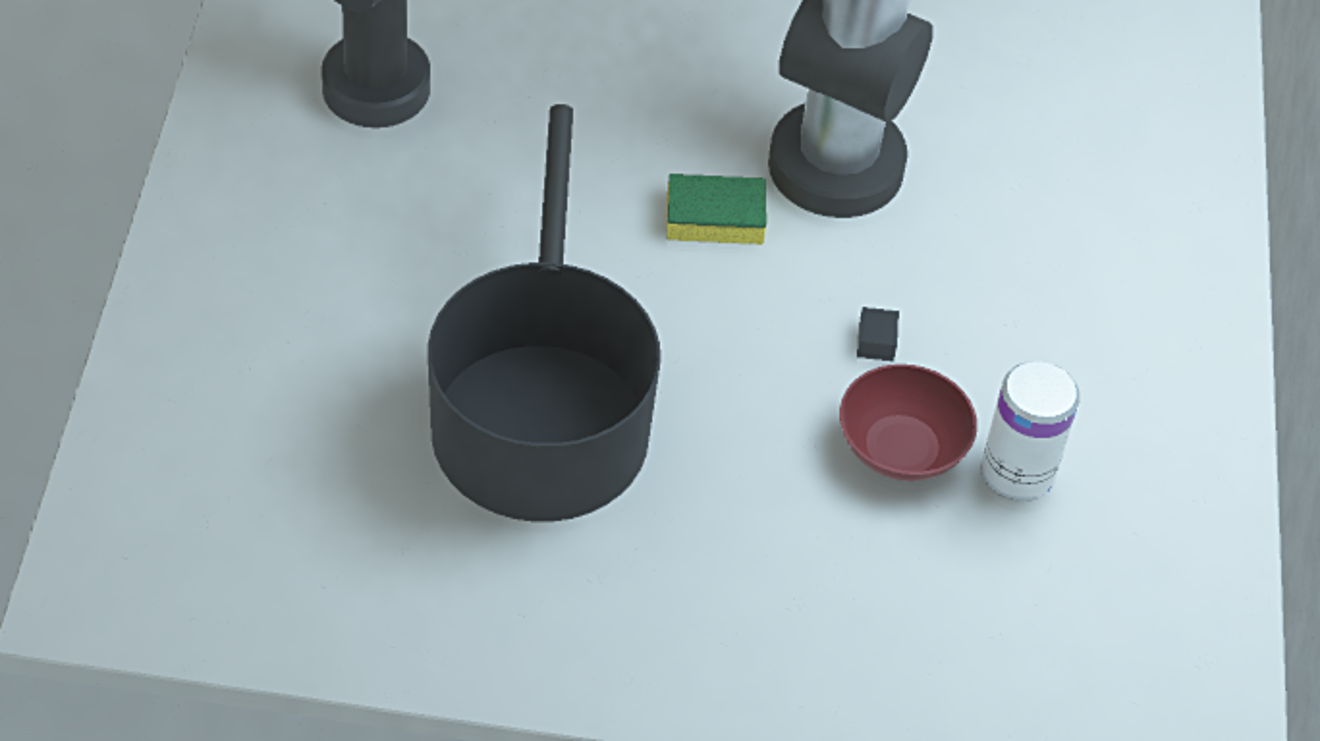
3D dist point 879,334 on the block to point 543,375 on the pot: 31 cm
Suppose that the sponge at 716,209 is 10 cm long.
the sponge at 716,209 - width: 7 cm
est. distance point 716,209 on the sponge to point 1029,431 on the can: 43 cm
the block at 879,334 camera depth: 263 cm
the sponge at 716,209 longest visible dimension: 10 cm
